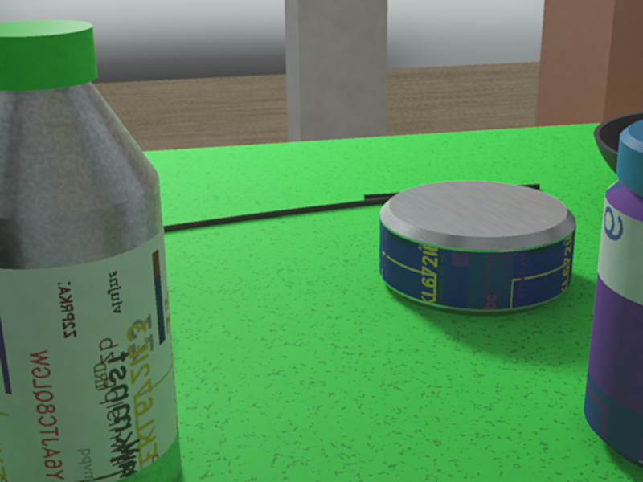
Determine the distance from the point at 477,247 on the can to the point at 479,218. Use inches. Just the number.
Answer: 1
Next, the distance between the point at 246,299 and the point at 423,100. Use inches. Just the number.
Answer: 152.6
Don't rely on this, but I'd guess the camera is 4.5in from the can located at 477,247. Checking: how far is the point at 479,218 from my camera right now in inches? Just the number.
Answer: 15.4
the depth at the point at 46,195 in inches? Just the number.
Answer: 8.8
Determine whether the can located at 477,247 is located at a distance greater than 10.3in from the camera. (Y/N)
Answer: Y
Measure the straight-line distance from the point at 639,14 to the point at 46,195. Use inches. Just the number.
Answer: 65.3
